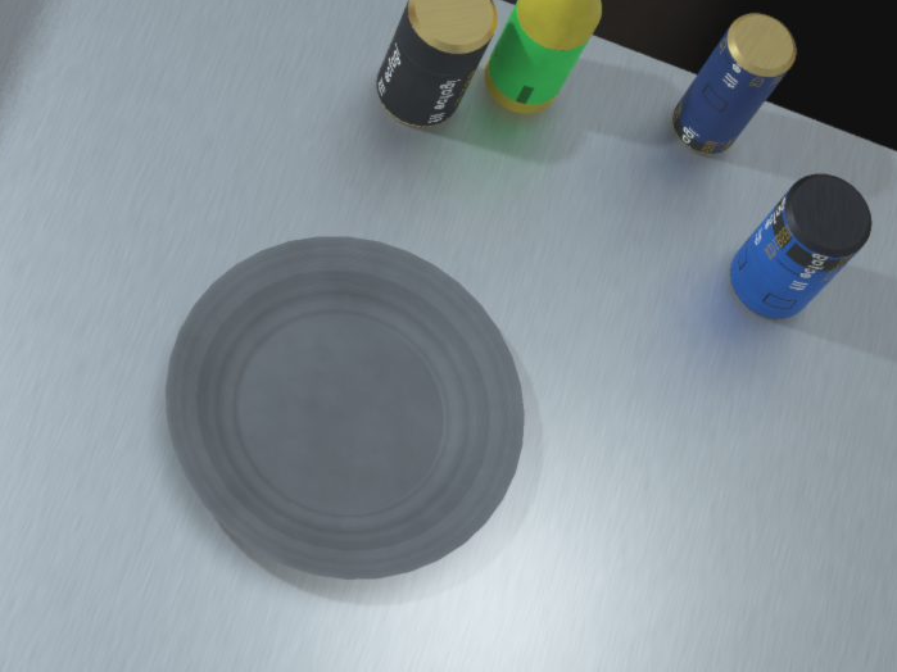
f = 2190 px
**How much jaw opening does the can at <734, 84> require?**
Something like 5 centimetres.

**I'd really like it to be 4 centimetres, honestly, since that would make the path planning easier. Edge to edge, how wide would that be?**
About 5 centimetres.

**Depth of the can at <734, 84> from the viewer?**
I'd say 161 centimetres.

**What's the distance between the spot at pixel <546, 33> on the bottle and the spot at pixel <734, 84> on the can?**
They're about 15 centimetres apart.

